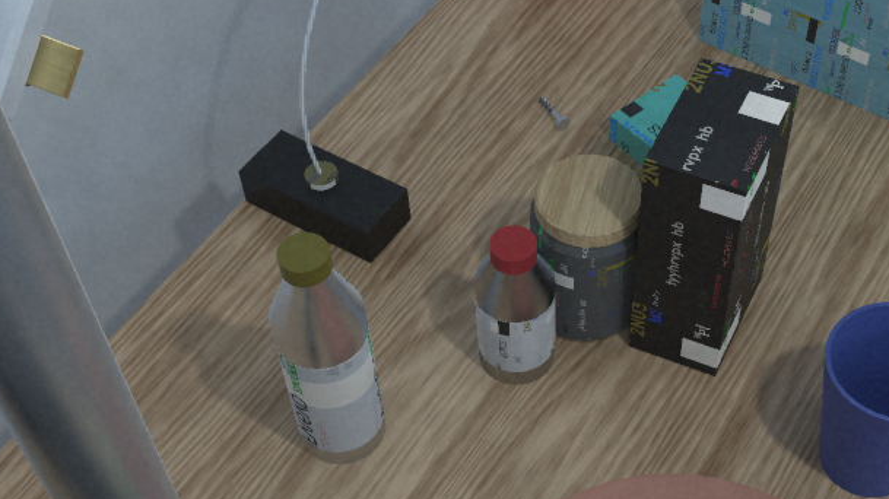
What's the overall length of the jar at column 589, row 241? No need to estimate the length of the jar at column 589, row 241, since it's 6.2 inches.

6.2 inches

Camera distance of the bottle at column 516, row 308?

roughly 43.1 inches

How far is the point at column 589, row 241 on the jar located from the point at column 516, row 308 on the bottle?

roughly 3.1 inches

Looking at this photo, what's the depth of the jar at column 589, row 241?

roughly 43.2 inches

